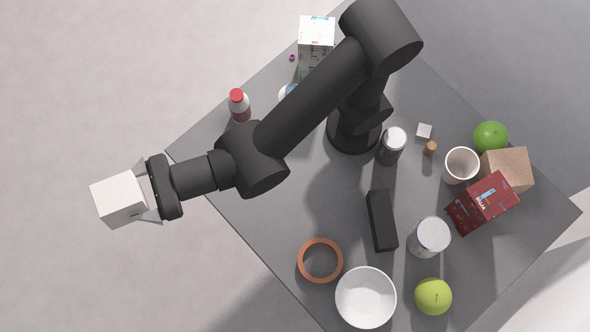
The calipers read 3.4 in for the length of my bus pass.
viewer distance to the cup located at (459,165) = 54.7 in.
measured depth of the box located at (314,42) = 49.9 in.
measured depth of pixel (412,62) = 57.8 in.
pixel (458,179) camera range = 51.3 in.
